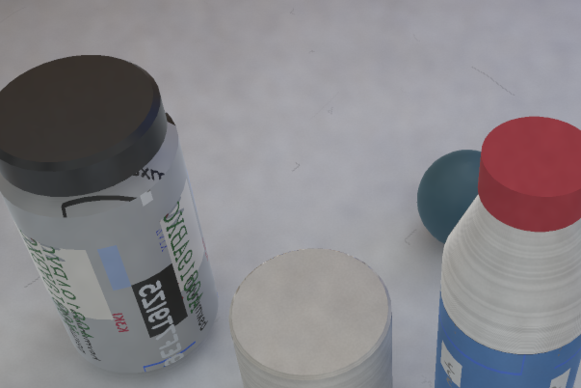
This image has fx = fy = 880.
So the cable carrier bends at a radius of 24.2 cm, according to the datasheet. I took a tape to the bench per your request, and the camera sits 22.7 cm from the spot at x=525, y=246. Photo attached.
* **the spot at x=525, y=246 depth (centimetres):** 22.7
